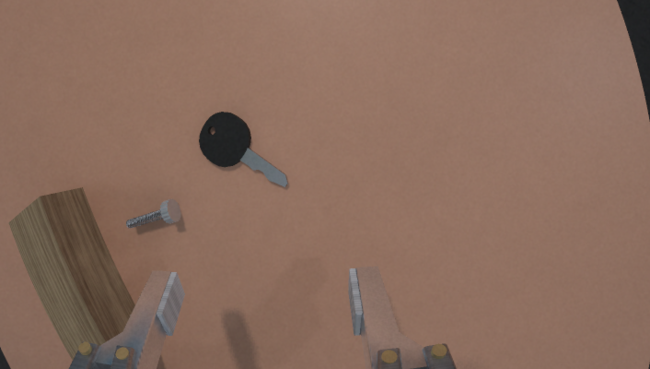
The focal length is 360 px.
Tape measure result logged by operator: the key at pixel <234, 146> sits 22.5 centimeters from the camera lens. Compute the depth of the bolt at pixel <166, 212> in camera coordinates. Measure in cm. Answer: That's 22.5 centimeters.
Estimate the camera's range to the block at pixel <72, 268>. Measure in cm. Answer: The depth is 21.3 centimeters.
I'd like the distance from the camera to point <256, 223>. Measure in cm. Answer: That's 23.4 centimeters.
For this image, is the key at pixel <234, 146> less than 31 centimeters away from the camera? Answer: Yep
